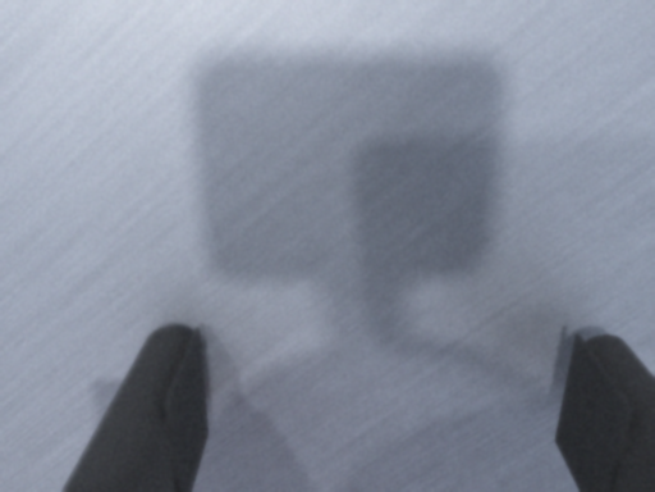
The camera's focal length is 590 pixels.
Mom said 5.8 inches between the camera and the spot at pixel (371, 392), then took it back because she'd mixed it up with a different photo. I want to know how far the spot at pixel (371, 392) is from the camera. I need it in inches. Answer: 4.6
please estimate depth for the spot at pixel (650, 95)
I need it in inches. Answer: 3.8
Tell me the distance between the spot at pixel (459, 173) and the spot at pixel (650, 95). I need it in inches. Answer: 1.3
